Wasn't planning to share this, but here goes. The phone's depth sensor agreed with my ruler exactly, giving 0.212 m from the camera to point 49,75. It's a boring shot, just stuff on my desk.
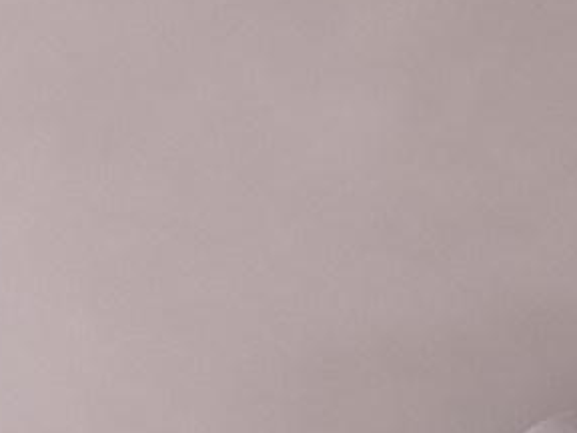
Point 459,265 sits 0.196 m from the camera.
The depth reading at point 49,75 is 0.212 m.
